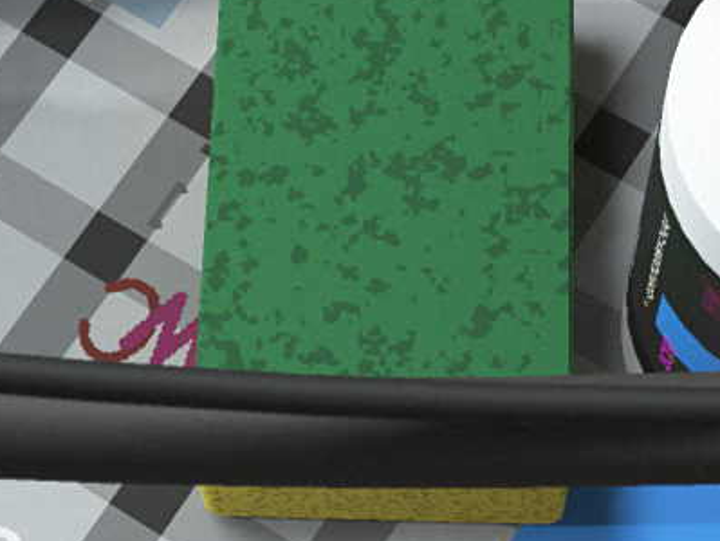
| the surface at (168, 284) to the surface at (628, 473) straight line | 31 cm. |
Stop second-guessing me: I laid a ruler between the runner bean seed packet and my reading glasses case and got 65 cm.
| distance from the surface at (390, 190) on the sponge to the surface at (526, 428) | 27 cm. |
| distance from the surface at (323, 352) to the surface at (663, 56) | 11 cm. |
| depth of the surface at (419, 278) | 47 cm. |
